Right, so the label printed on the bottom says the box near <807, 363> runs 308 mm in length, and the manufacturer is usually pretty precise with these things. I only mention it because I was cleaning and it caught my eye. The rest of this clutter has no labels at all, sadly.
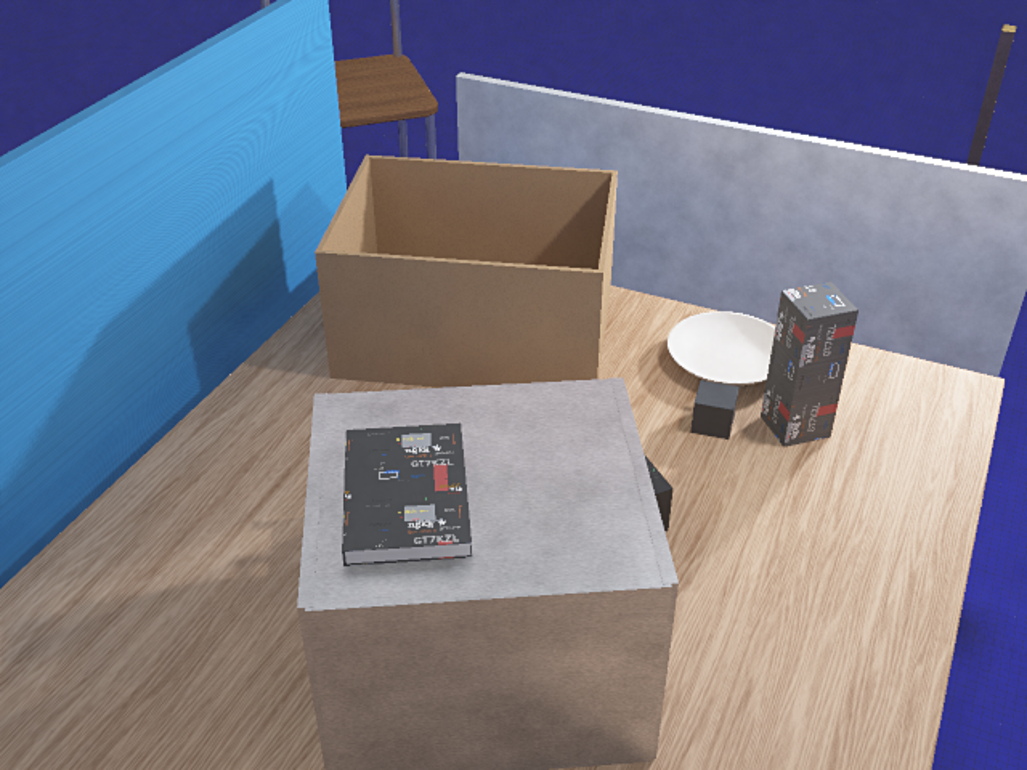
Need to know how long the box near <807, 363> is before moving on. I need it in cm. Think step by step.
True size = 30.8 cm, as given
So the length is 30.8 cm.
